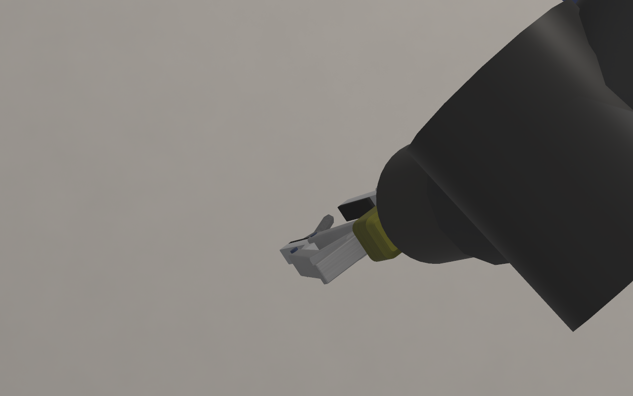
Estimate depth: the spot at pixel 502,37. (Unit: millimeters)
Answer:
Approximately 2059 millimeters.
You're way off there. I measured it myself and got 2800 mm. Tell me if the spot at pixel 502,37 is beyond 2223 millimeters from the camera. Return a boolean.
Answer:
True
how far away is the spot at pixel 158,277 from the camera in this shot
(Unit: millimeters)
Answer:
Approximately 2744 millimeters.
